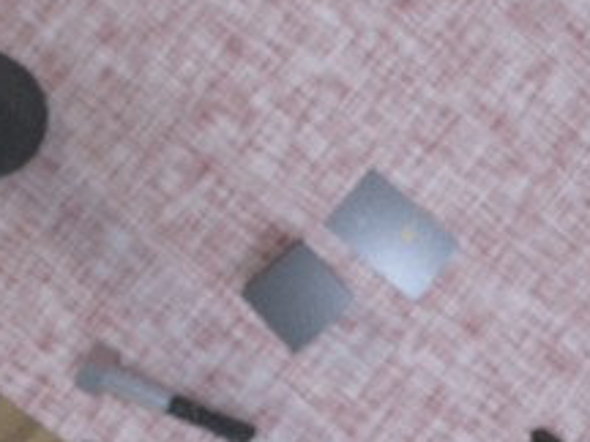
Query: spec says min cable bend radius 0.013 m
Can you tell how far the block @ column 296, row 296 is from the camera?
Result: approx. 0.36 m
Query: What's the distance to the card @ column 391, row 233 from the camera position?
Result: approx. 0.41 m
